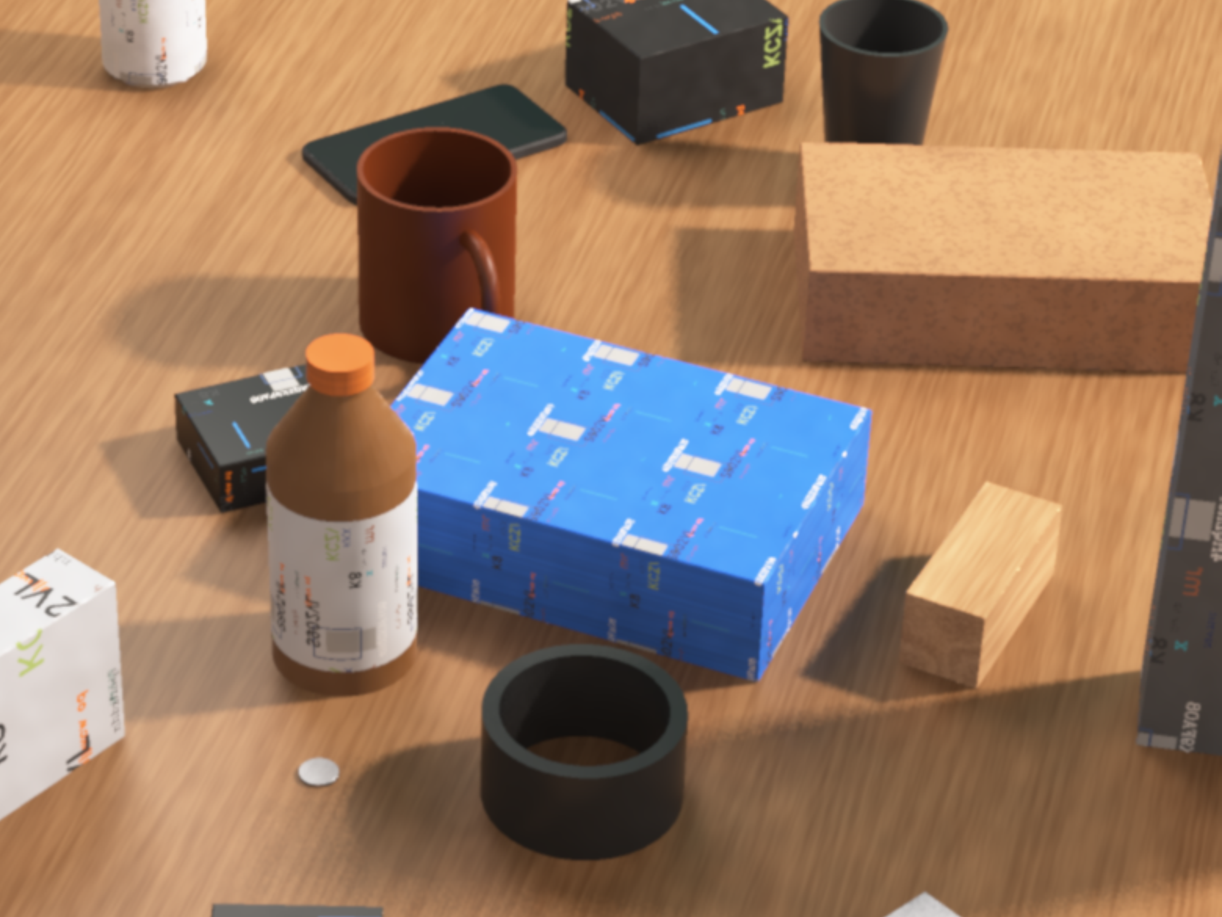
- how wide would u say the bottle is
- 0.07m
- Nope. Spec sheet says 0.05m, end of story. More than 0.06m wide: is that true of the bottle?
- Nope
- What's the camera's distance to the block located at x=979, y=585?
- 1.23m
